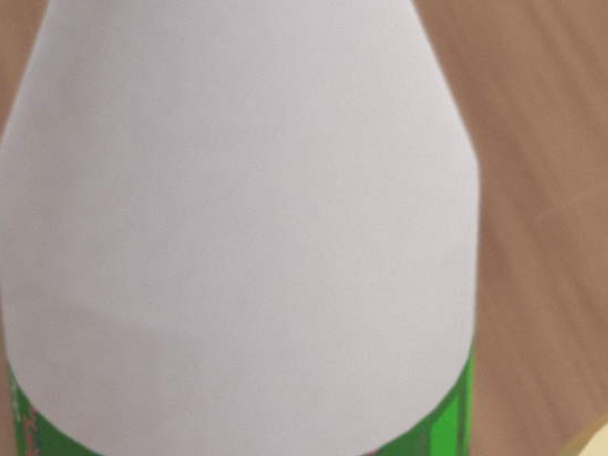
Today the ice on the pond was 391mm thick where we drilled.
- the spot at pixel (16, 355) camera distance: 327mm
